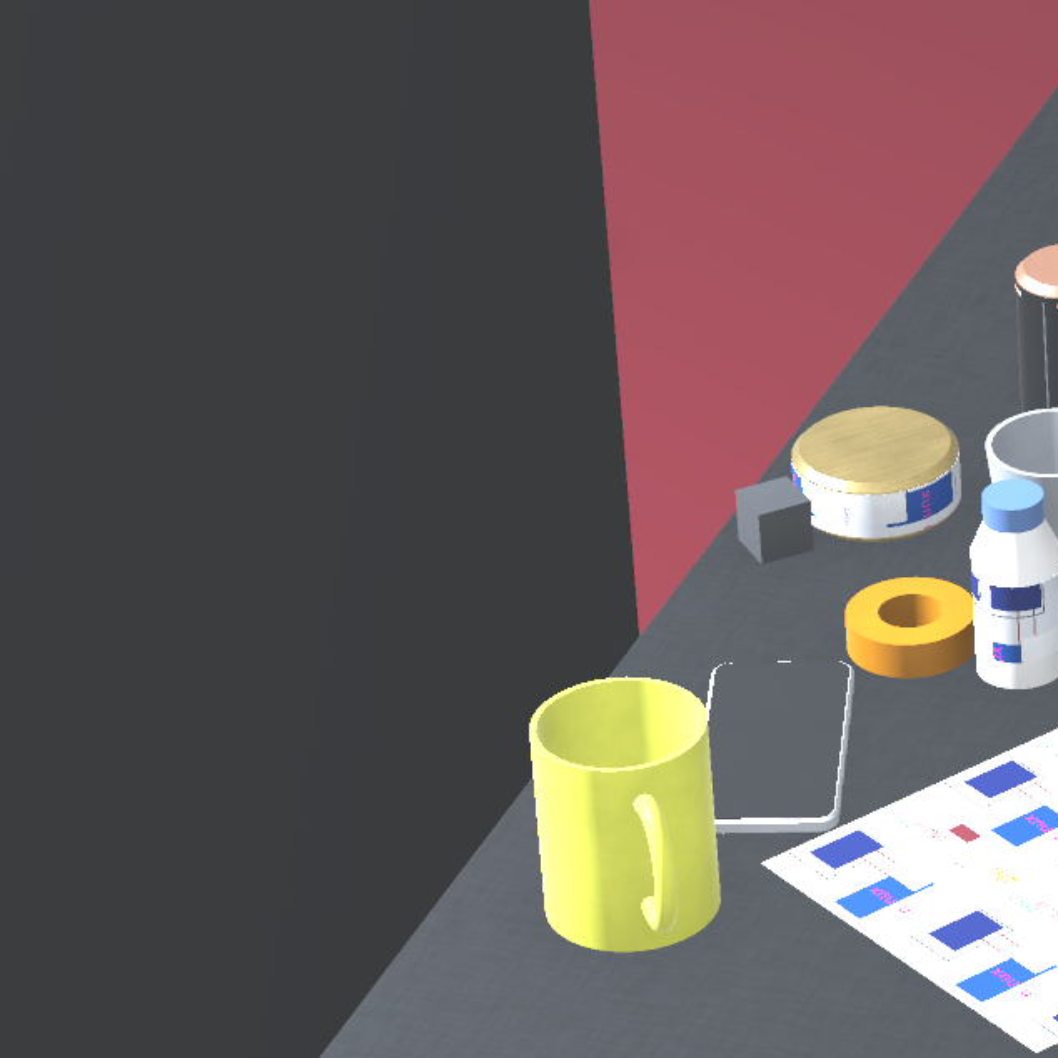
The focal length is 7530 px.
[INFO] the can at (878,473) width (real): 0.08 metres
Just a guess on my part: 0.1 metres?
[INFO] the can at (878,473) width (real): 0.08 metres
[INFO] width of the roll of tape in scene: 0.06 metres
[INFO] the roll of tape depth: 3.69 metres
